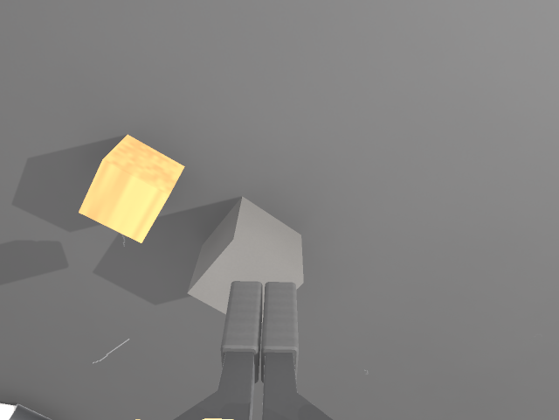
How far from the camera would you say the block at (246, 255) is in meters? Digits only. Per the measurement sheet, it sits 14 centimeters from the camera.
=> 0.14
